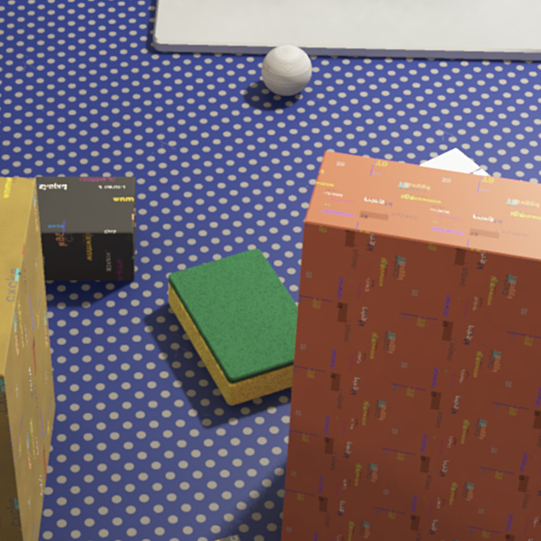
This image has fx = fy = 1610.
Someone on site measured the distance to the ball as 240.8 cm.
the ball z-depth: 240.8 cm
